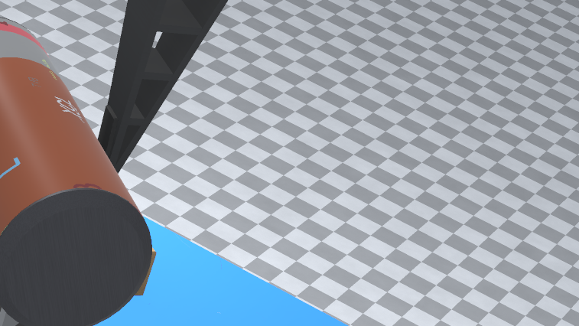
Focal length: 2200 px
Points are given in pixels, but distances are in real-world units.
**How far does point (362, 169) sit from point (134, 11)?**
Approximately 94.5in.

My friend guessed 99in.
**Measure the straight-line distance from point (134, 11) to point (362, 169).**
Roughly 94.5in.

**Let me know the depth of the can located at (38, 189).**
27in.

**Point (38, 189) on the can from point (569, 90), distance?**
They're about 117.4in apart.

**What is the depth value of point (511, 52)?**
Roughly 145in.

